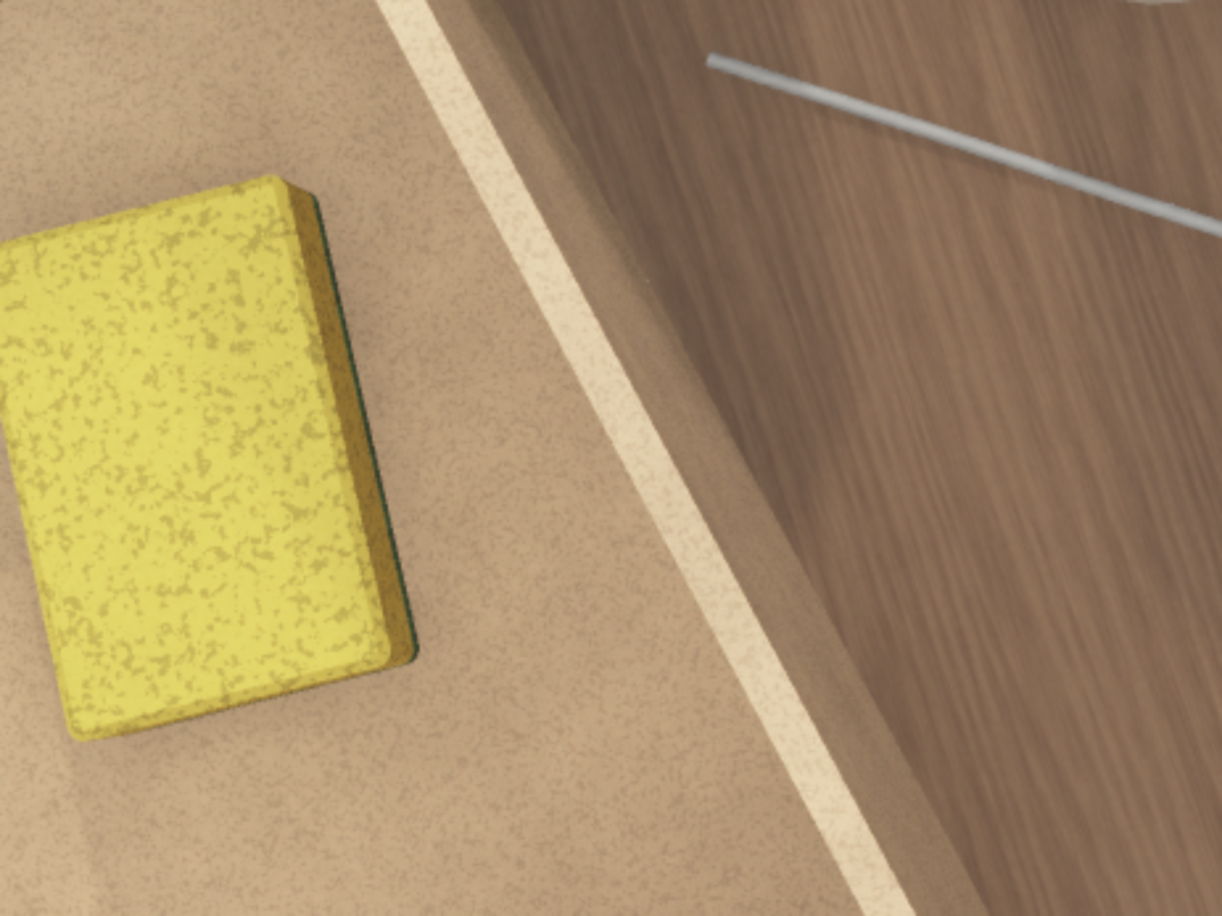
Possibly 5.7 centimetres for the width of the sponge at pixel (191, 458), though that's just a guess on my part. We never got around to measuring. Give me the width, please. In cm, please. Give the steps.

Distance from the camera ~ 84.2 cm
Edge pixels: (20, 495), (365, 417)
Apparent span = sqrt((365 - 20)**2 + (495 - 417)**2) = 354 px
Focal length ~ 4630 px
Real span = distance from the camera * apparent span / focal length = 84.2 * 354 / 4630 = 6.4 cm
